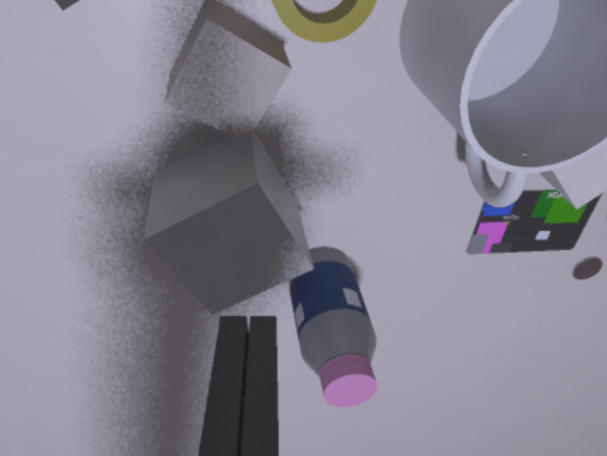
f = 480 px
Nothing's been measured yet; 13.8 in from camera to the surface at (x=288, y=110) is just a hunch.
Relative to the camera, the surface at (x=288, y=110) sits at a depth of 10.4 in.
